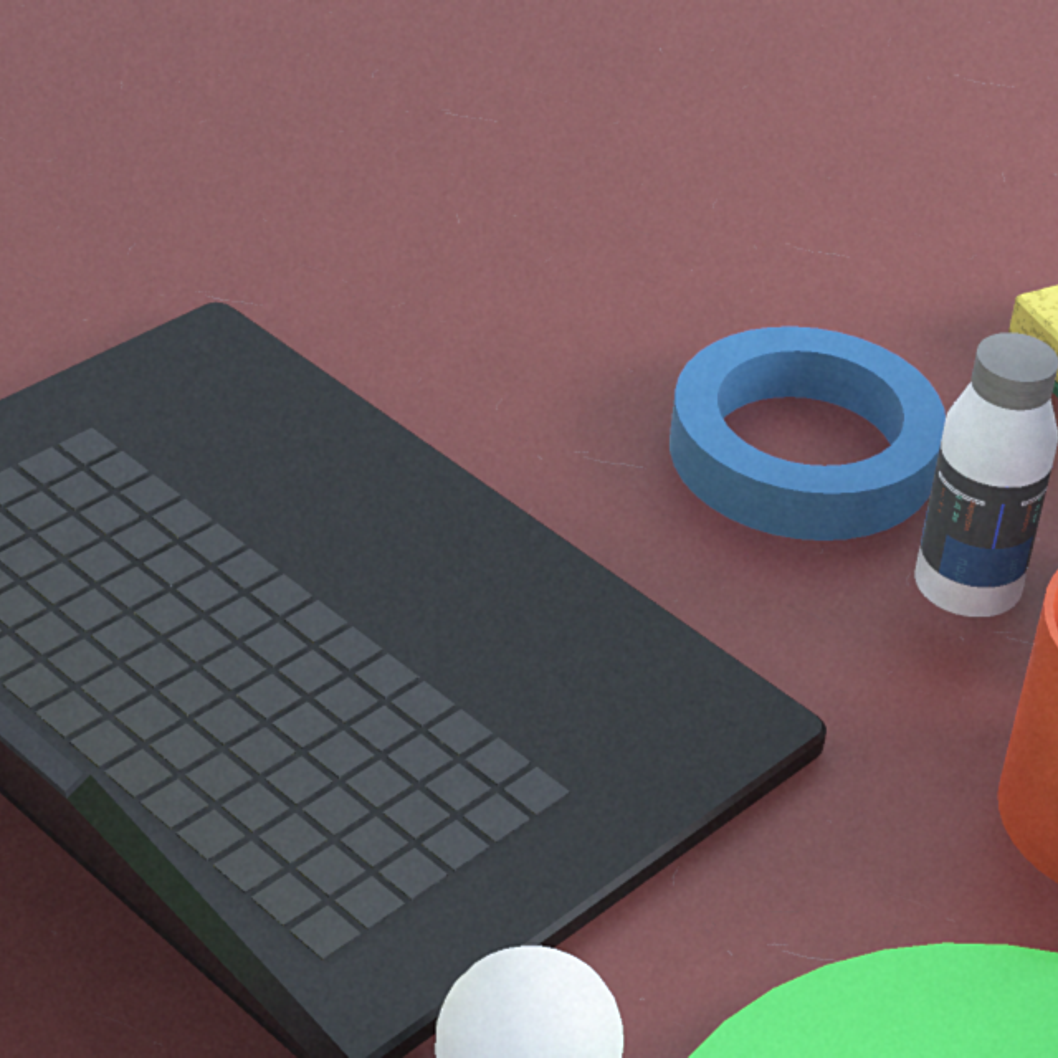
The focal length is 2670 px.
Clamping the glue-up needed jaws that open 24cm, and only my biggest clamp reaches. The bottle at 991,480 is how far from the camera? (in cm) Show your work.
Physical span ~ 4.1 cm
Edges: (938, 463), (1046, 486)
Apparent span = sqrt((1046 - 938)**2 + (486 - 463)**2) = 110 px
Distance = focal length * physical span / apparent span = 2670 * 4.1 / 110 = 99.5 cm
